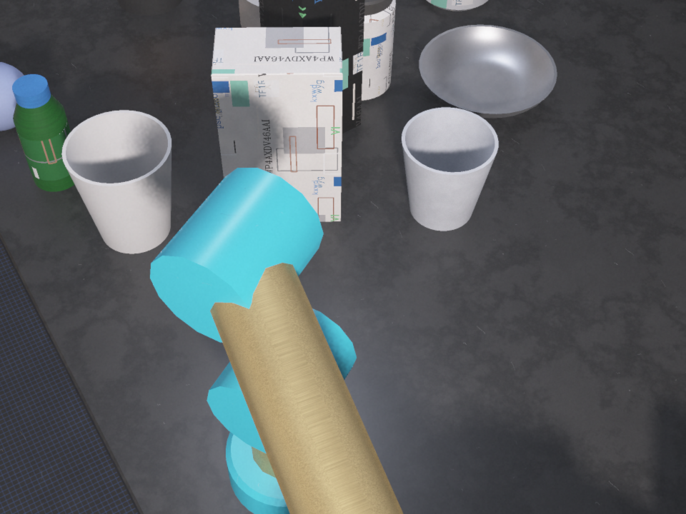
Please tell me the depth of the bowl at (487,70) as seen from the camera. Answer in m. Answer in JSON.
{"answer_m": 1.015}
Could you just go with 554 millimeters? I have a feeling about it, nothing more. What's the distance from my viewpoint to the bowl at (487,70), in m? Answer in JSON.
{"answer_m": 1.015}
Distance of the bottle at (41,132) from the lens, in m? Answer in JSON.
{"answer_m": 0.845}
